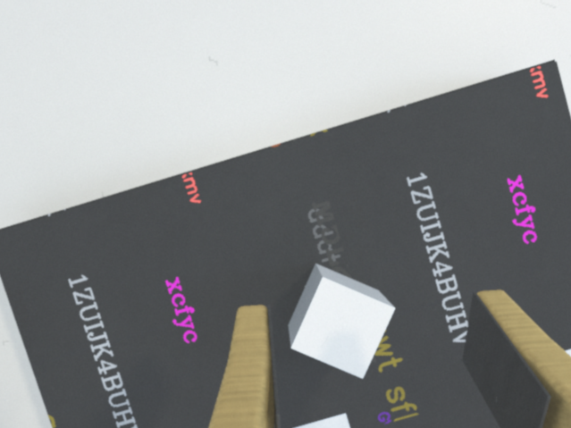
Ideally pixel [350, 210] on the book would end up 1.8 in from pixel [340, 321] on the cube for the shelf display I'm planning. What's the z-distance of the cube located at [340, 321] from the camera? 7.1 in
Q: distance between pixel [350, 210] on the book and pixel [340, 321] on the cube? 1.9 in
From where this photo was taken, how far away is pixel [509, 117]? 8.1 in
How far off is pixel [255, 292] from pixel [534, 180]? 4.7 in
